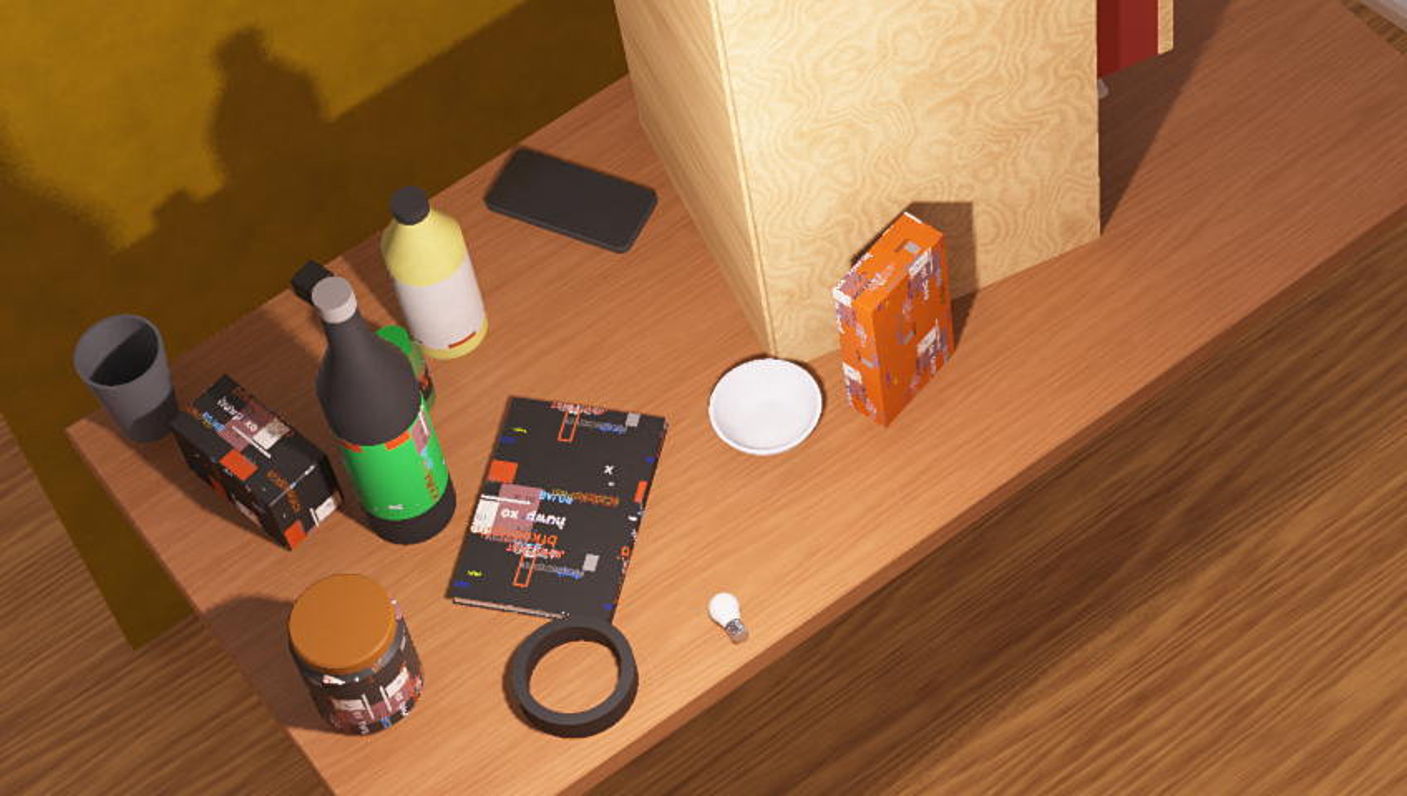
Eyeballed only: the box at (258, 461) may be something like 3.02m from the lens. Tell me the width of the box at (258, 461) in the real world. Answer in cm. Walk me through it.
Depth ≈ 253.7 cm
Endpoints: (227, 498), (287, 425)
Size in pixels = √((287 - 227)² + (498 - 425)²) = 94 px
Focal length ≈ 3140 px
Actual size = depth × size in pixels / focal length = 253.7 × 94 / 3140 = 7.6 cm
